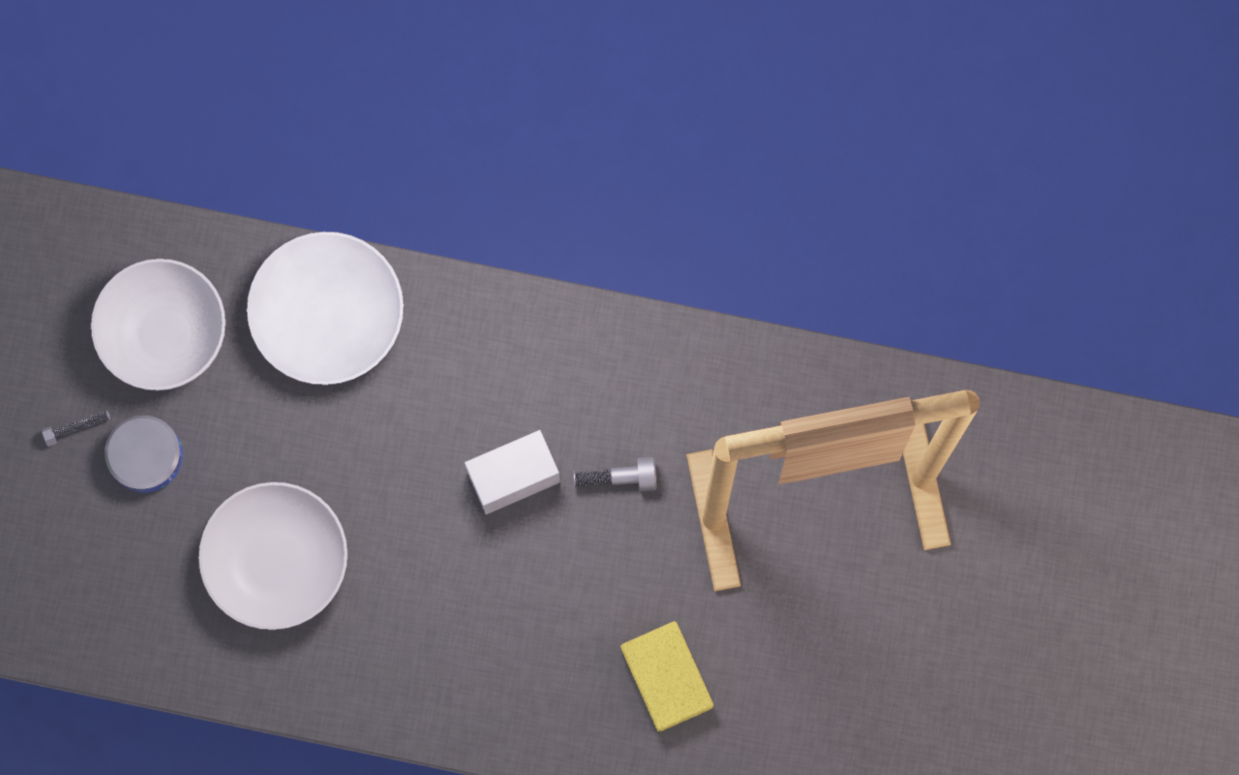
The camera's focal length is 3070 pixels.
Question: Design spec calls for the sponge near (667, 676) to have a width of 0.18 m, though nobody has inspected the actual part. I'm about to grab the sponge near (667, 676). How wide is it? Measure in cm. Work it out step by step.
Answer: Depth ≈ 345.5 cm
Edge pixels: (639, 689), (694, 664)
Apparent span = √((694 − 639)² + (689 − 664)²) = 60 px
True span = depth × apparent span ÷ focal length = 345.5 × 60 ÷ 3070 = 6.8 cm
